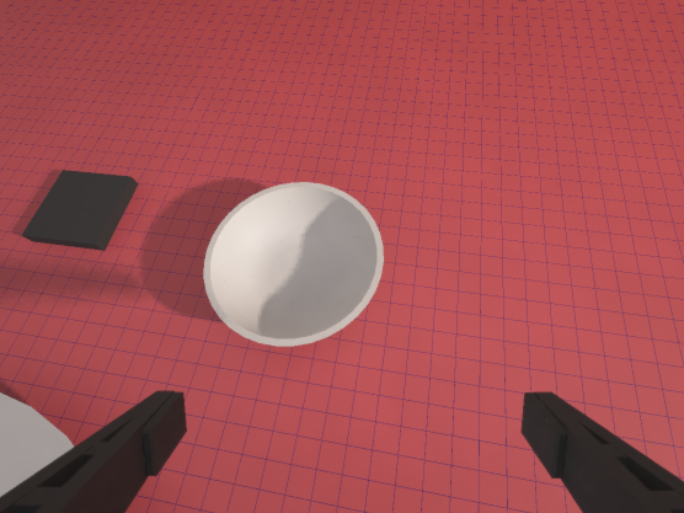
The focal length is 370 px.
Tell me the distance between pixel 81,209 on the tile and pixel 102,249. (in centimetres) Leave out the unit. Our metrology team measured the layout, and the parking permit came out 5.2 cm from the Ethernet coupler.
2.9
